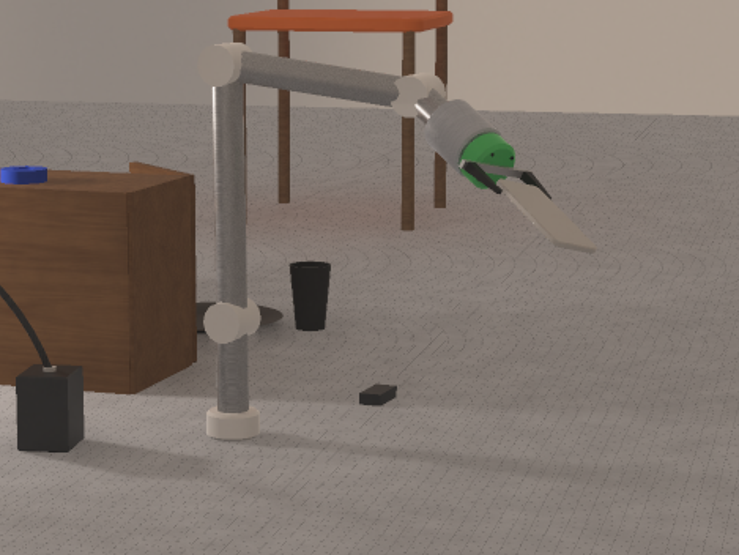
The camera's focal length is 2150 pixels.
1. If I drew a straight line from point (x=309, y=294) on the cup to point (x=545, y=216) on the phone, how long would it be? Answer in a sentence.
The straight-line distance between point (x=309, y=294) on the cup and point (x=545, y=216) on the phone is 1.03 meters.
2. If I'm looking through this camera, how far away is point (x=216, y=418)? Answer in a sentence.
The depth of point (x=216, y=418) is 2.79 meters.
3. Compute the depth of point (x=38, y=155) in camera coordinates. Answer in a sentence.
Measured from the camera, point (x=38, y=155) is 6.17 meters away.
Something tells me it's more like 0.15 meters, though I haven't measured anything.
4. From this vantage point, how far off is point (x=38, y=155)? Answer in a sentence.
Along the camera's viewing axis, point (x=38, y=155) is 6.17 meters out.
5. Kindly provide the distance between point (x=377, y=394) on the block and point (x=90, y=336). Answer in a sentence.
A string stretched from point (x=377, y=394) on the block to point (x=90, y=336) would measure 0.42 meters.
